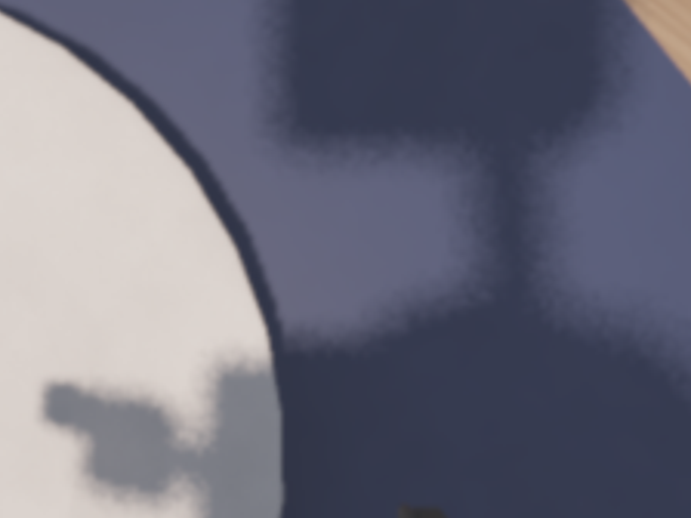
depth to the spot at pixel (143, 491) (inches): 7.4
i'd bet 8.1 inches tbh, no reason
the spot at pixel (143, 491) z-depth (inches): 7.4
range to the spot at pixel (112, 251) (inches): 7.4
